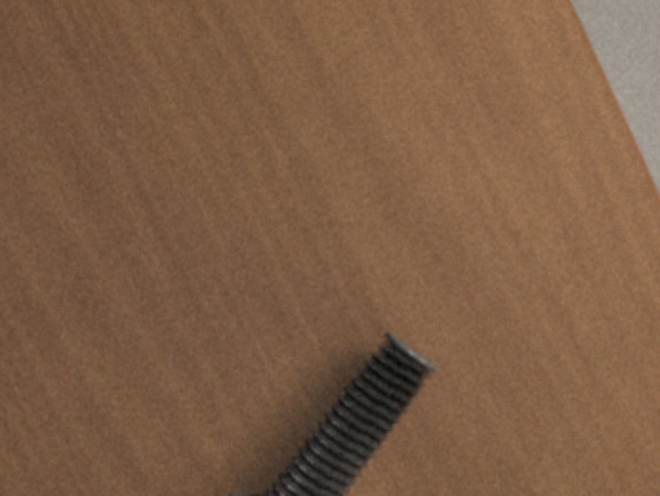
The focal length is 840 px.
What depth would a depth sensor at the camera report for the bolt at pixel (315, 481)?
18.8 centimeters
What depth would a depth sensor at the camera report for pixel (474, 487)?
20.5 centimeters
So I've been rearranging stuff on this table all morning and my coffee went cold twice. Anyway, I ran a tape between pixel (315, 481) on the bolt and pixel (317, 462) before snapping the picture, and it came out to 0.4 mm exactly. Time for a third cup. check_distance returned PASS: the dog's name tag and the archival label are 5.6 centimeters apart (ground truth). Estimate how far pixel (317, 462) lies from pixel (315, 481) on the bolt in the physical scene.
That 0.4 mm doesn't fit this picture. I'd estimate 0.4 centimeters.
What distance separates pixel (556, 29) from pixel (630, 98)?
67.5 centimeters
